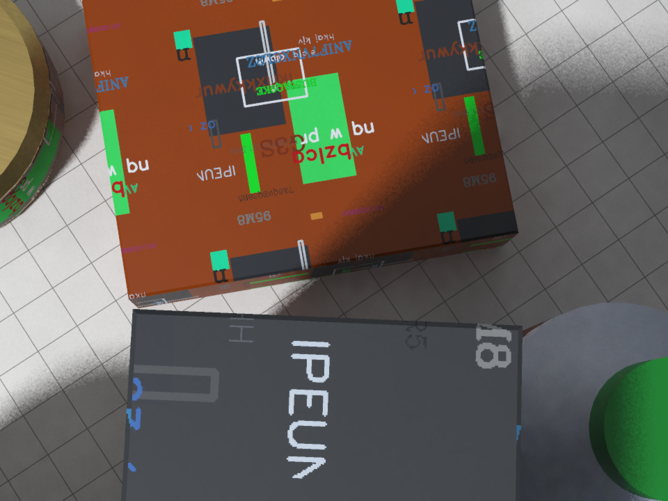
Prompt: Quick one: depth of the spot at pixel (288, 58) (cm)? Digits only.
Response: 39.1

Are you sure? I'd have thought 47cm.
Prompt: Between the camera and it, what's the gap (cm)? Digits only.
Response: 39.1

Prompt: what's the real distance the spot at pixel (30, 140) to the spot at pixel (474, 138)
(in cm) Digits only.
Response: 13.4

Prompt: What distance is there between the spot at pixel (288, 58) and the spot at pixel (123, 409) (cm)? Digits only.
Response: 12.2

